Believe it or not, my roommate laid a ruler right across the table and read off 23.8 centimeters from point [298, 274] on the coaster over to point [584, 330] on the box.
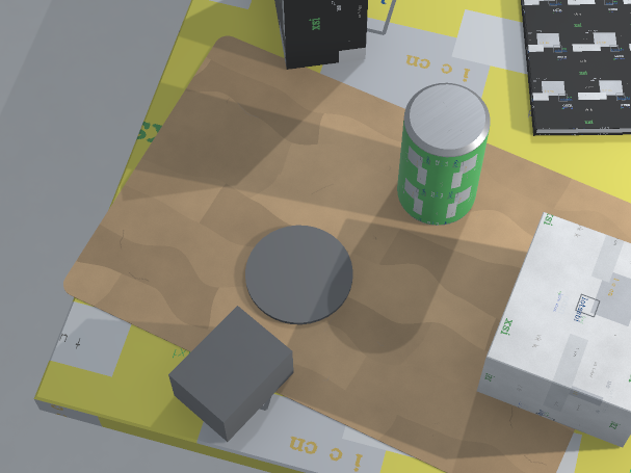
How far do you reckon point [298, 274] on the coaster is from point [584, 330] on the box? Based on your figure, 23.8 centimeters.
